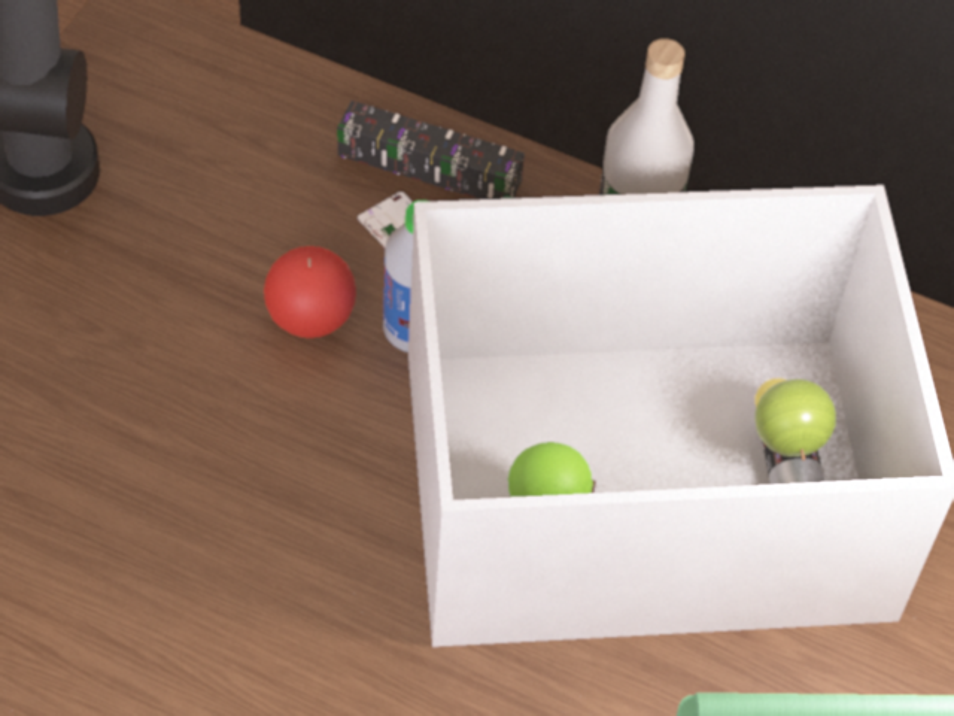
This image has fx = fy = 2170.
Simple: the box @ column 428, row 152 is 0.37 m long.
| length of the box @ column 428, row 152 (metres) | 0.37 |
